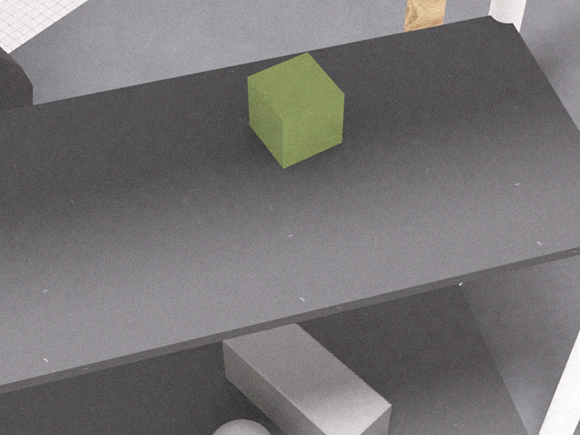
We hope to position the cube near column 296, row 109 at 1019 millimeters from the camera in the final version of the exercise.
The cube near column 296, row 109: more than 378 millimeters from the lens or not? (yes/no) yes
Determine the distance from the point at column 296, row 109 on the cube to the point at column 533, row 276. 341 millimeters
